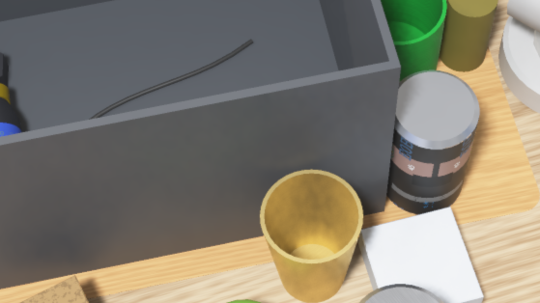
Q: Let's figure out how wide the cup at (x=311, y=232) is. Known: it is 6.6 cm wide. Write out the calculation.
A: Actual size: about 6.6 cm (your figure)
Answer: 6.6 cm
